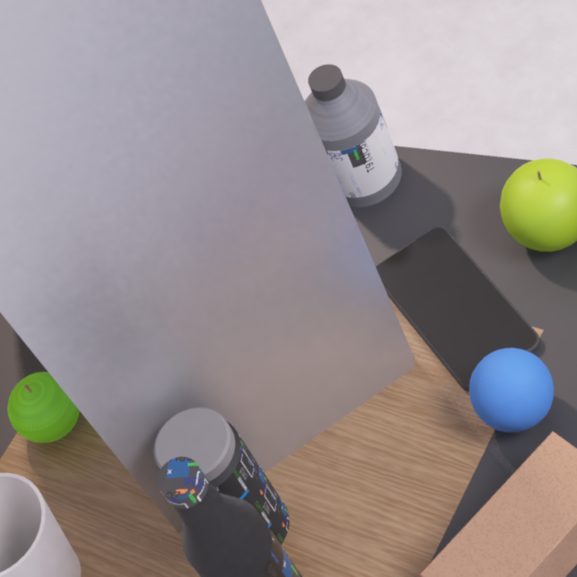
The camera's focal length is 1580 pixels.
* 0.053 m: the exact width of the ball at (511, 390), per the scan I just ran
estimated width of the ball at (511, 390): 0.053 m.
